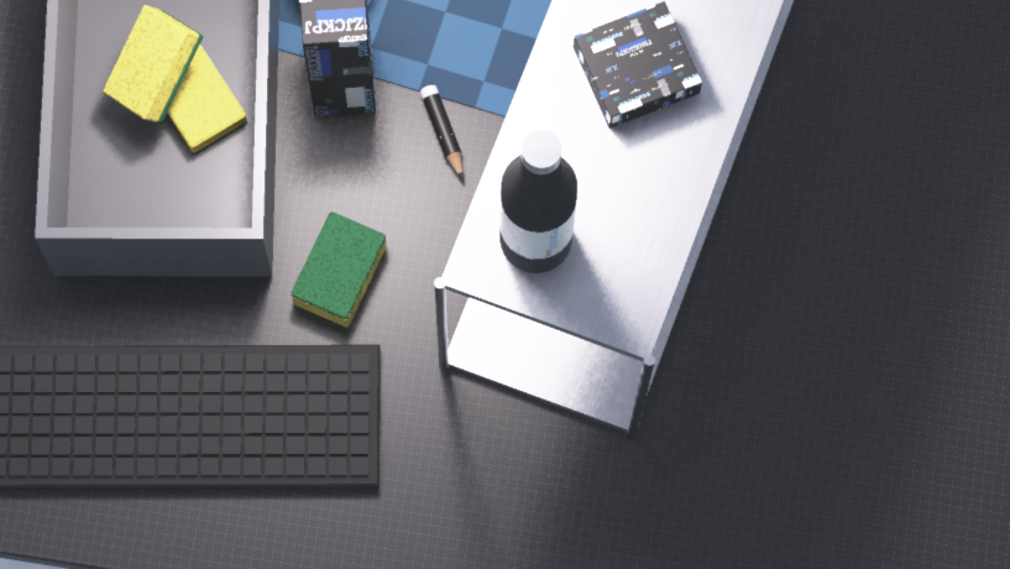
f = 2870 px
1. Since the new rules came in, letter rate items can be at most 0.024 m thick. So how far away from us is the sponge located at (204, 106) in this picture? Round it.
about 2.6 m
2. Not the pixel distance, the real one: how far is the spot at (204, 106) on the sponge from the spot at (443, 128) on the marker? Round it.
about 0.2 m
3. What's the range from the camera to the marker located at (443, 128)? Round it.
about 2.6 m
